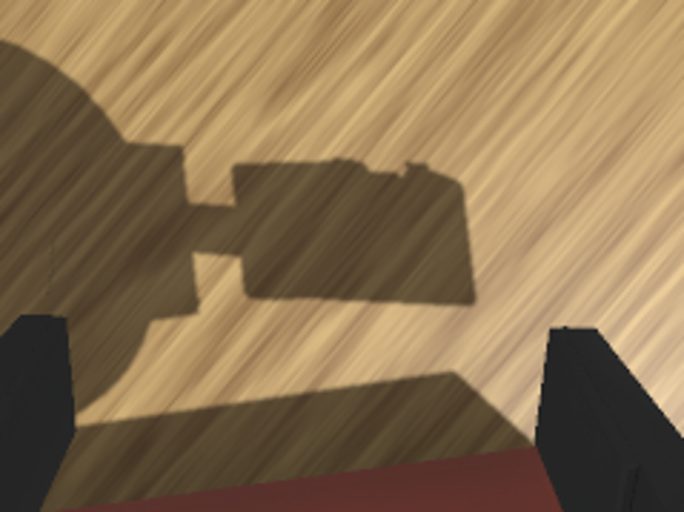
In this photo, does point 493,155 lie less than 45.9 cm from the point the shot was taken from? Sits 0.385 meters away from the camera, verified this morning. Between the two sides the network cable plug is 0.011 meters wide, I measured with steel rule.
yes
